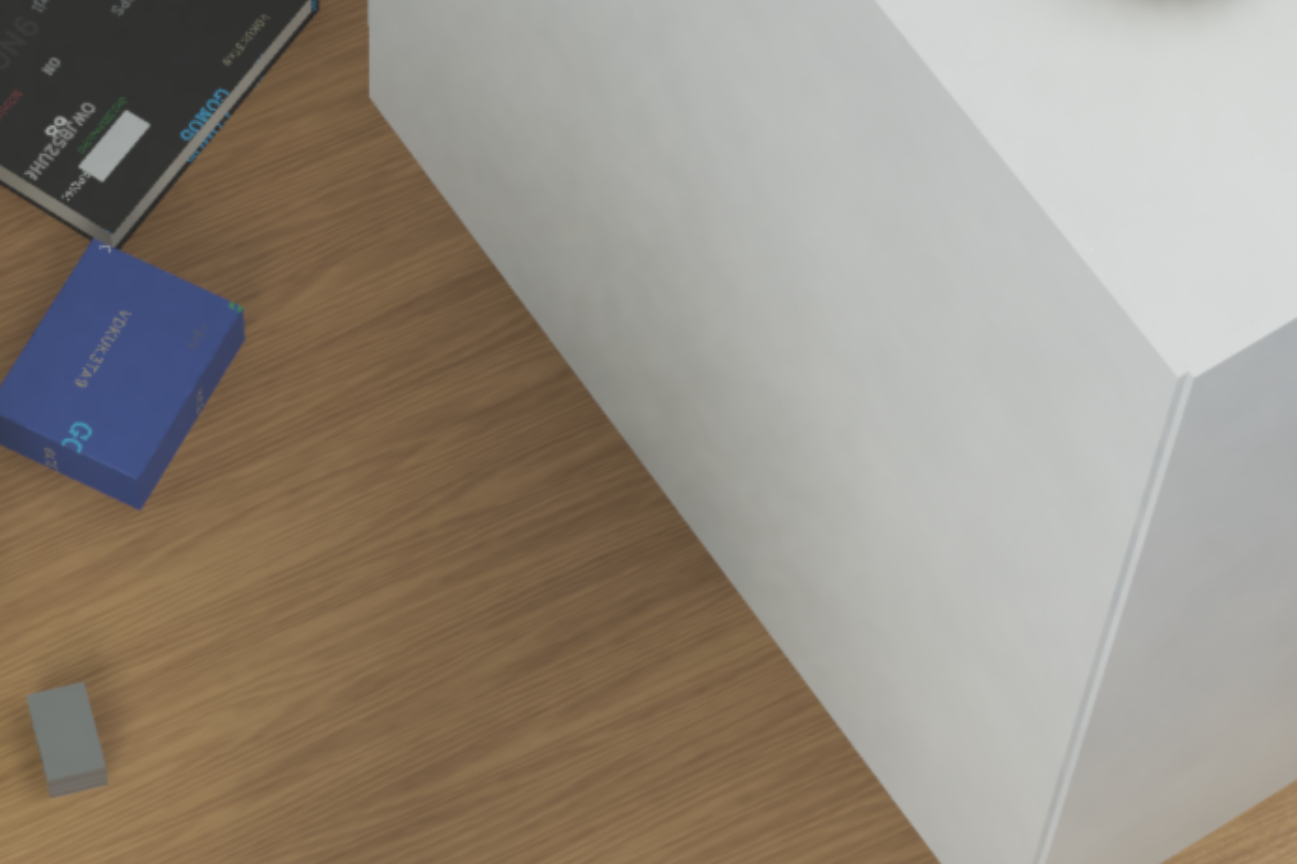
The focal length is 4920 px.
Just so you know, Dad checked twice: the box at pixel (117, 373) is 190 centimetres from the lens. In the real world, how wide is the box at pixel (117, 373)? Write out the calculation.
Distance from the camera = 190.0 cm (from the question)
Edges: (38, 325), (193, 420)
Apparent span = √((193 - 38)² + (420 - 325)²) = 182 px
True span = distance from the camera × apparent span / focal length = 190.0 × 182 / 4920 = 7.0 cm
